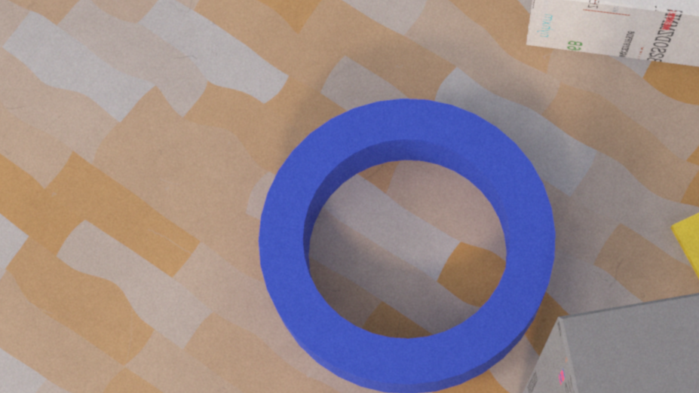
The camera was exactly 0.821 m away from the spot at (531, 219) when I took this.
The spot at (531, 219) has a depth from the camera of 0.821 m.
